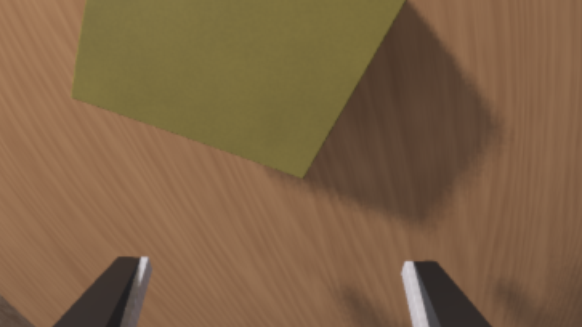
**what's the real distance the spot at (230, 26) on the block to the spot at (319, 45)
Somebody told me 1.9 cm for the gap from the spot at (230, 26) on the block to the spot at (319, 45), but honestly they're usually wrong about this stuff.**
2 cm

